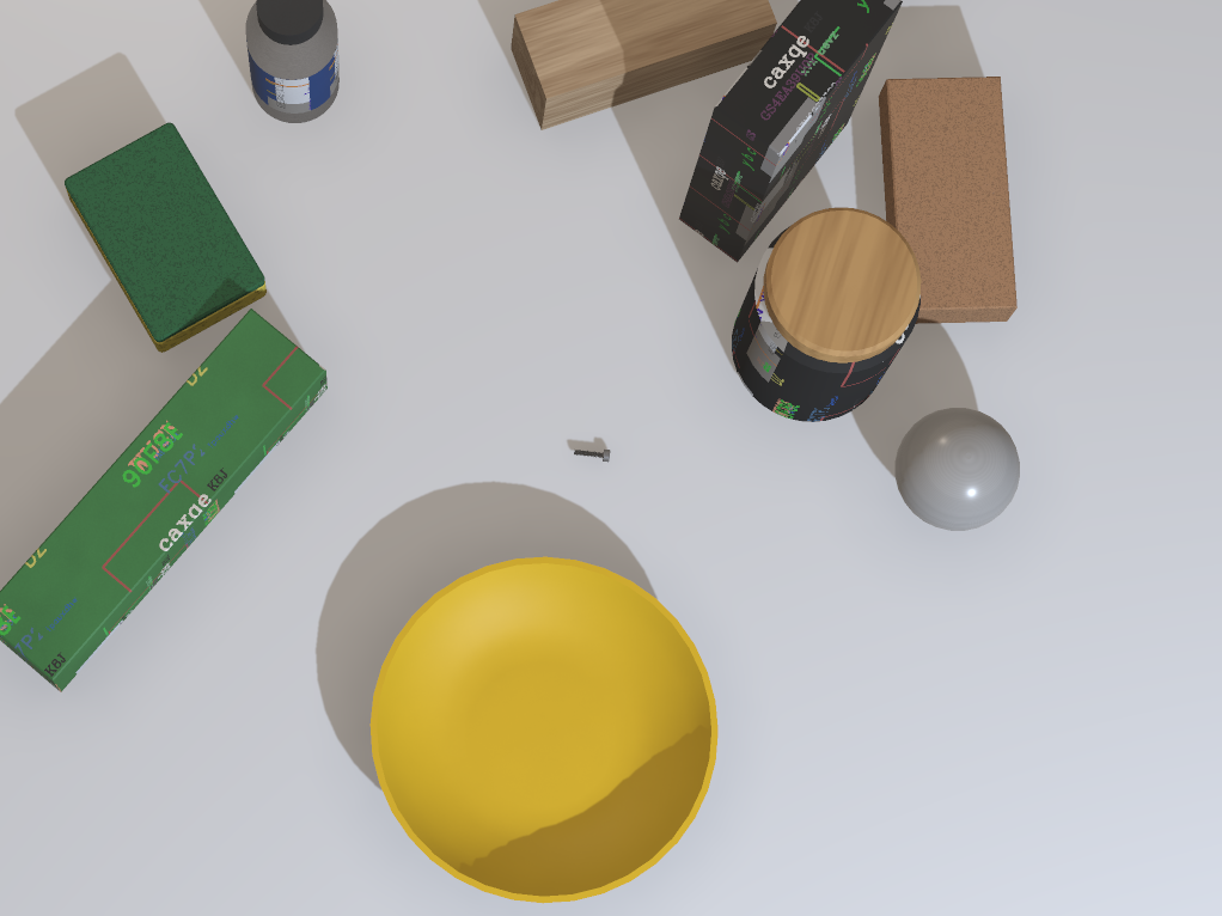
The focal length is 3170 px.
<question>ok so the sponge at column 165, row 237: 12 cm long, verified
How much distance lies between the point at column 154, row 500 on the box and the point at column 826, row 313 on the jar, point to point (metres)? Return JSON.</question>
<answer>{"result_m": 0.4}</answer>
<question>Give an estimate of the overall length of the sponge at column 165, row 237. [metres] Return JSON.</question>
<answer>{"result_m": 0.12}</answer>
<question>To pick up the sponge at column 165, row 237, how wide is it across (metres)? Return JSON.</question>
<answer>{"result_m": 0.08}</answer>
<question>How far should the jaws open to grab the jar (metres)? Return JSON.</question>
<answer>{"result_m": 0.09}</answer>
